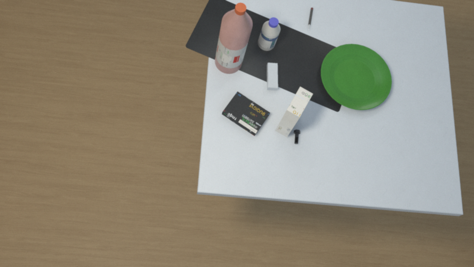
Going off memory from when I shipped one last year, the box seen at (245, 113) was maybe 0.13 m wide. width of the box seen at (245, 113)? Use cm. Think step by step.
Depth ~ 158.8 cm
Edges: (229, 102), (262, 124)
Size in pixels = sqrt((262 - 229)**2 + (124 - 102)**2) = 40 px
Focal length ~ 510 px
Actual size = depth * size in pixels / focal length = 158.8 * 40 / 510 = 12.5 cm
